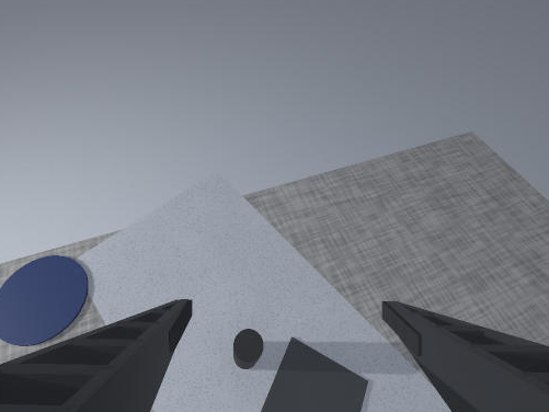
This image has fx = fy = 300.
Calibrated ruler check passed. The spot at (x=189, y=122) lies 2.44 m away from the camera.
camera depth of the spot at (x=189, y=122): 2.44 m.
